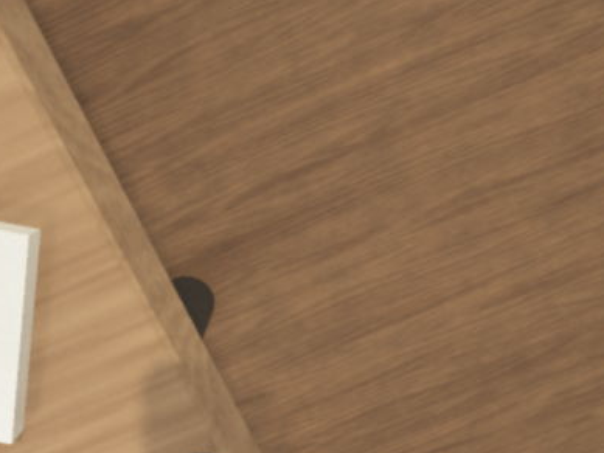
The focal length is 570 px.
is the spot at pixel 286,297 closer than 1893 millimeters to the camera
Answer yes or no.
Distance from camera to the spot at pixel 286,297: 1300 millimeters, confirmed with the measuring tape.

yes

